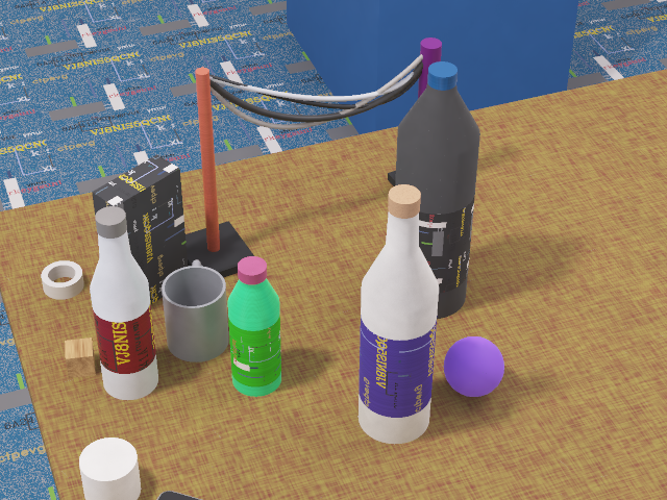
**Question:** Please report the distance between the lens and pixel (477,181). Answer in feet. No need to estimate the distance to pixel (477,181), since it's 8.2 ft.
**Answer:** 8.2 ft

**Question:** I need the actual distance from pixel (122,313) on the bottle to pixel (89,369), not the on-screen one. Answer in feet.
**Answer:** 0.6 ft

